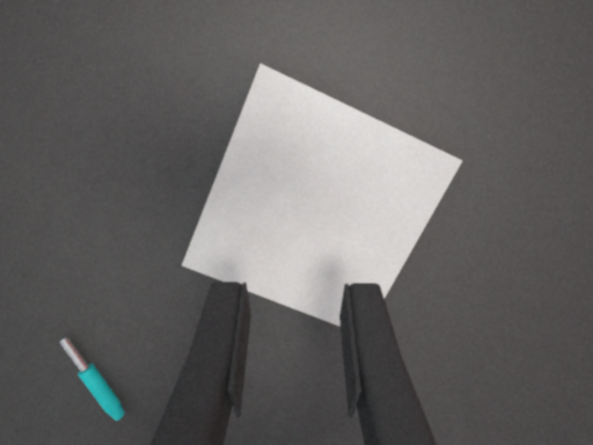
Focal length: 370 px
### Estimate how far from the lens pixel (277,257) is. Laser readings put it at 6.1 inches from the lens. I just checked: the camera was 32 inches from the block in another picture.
It's 6.1 inches away.

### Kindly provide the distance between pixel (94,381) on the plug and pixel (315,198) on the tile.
I get 5.2 inches.

